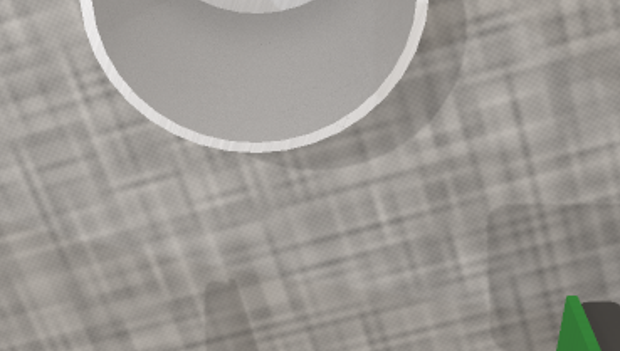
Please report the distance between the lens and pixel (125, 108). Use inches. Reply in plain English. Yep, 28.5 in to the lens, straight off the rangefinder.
28.5 in.

